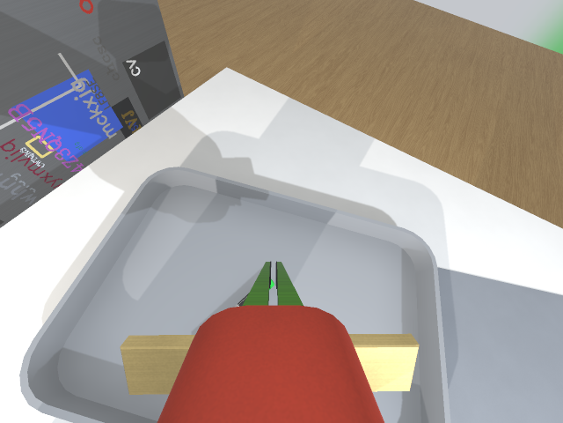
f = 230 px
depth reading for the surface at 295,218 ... 247 millimeters
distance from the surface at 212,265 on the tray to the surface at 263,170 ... 124 millimeters
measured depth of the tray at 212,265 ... 214 millimeters
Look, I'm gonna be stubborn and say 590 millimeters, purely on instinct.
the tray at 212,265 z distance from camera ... 214 millimeters
